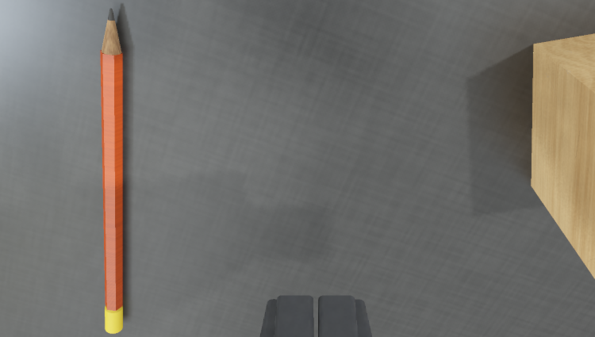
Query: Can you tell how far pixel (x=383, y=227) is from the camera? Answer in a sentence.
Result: The distance between the lens and pixel (x=383, y=227) is 20.9 centimeters.
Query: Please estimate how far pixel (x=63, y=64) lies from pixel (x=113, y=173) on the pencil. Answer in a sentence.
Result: The straight-line distance between pixel (x=113, y=173) on the pencil and pixel (x=63, y=64) is 4 centimeters.
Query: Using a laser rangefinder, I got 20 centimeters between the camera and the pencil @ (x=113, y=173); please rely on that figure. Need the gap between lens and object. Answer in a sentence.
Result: The camera depth at the pencil @ (x=113, y=173) is 20 centimeters.
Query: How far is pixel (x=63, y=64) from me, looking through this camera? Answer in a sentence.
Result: The distance between the lens and pixel (x=63, y=64) is 18.7 centimeters.
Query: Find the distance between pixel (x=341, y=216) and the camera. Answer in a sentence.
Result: The distance between the lens and pixel (x=341, y=216) is 21.5 centimeters.
